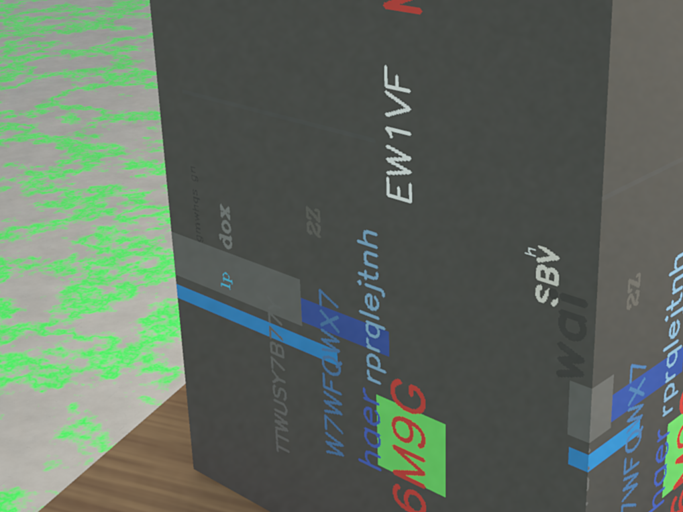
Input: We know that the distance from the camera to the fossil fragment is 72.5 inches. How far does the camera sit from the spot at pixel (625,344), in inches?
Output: 12.5 inches.
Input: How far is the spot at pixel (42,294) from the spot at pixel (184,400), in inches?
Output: 64.8 inches.
